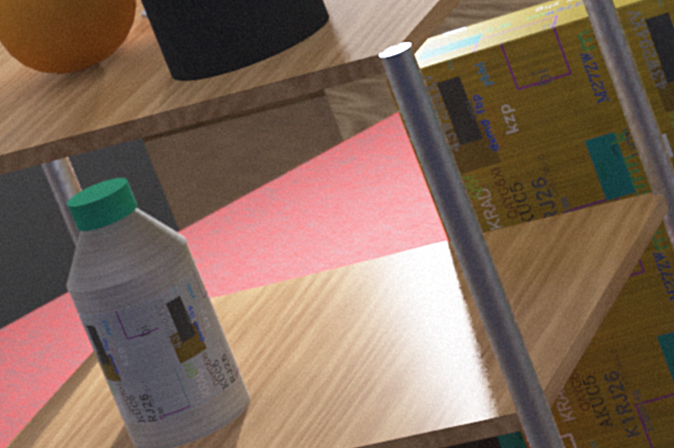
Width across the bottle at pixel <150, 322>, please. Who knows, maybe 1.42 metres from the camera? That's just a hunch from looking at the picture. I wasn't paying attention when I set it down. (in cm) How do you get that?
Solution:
Distance from the camera ≈ 152.3 cm
Edge pixels: (87, 336), (204, 287)
Size in the image = √((204 - 87)² + (336 - 287)²) = 127 px
Focal length ≈ 3260 px
Physical size = distance from the camera · size in the image / focal length = 152.3 · 127 / 3260 = 5.9 cm
